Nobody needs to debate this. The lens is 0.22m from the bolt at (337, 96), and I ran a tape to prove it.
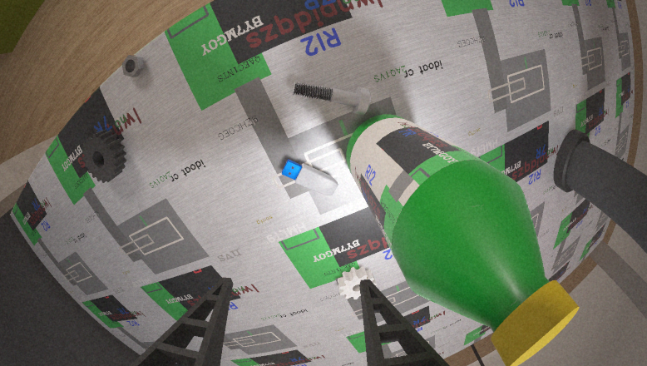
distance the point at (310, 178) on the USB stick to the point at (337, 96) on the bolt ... 0.09m
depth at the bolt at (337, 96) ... 0.22m
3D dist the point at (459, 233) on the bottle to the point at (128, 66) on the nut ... 0.321m
